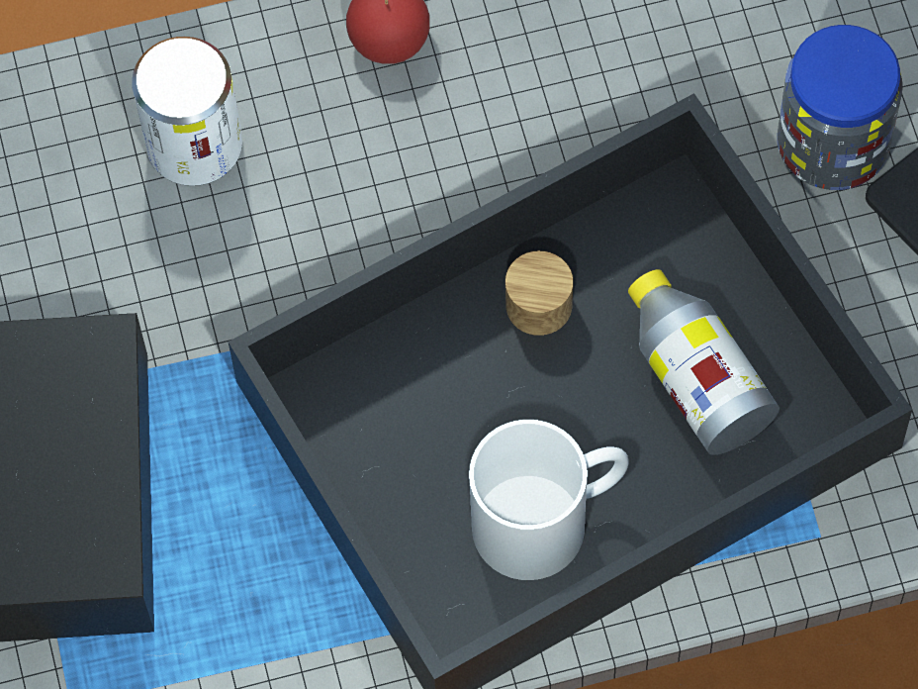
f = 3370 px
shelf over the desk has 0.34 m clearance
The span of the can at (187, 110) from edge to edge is 0.07 m.
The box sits 2.41 m from the camera.
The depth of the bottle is 2.46 m.
